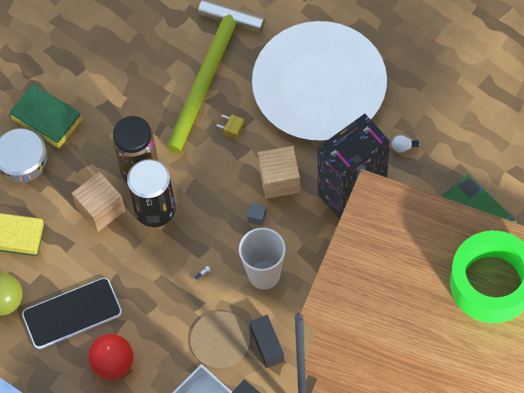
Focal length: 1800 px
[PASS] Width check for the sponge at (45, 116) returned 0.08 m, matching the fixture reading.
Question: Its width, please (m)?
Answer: 0.08 m.

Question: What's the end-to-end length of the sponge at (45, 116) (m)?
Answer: 0.13 m.

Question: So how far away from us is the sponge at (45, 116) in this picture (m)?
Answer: 3.6 m.

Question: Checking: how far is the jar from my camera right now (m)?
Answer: 3.42 m.

